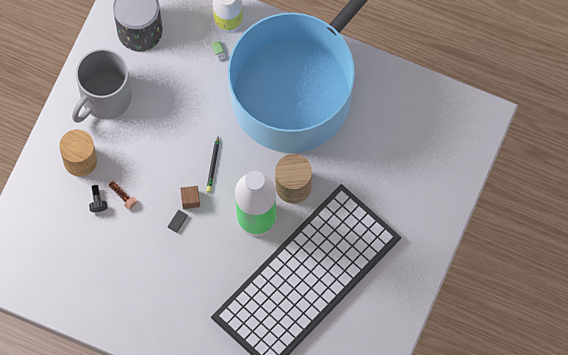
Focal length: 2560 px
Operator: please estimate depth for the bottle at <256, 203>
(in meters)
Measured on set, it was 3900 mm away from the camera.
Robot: That's 3.9 metres.
